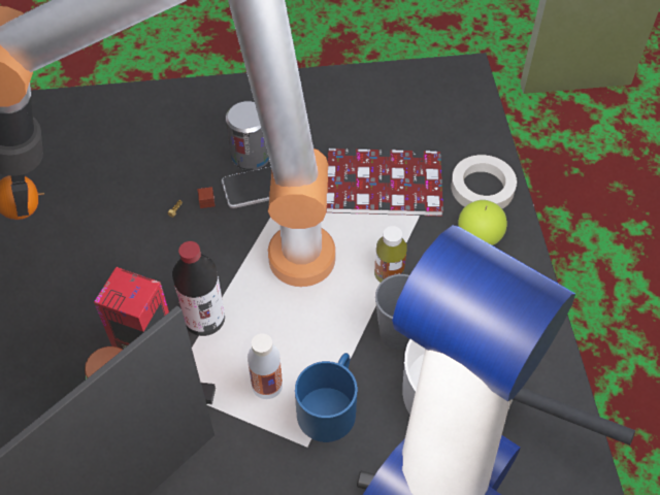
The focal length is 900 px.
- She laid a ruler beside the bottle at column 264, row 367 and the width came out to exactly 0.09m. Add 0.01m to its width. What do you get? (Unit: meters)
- That comes to 0.1m.
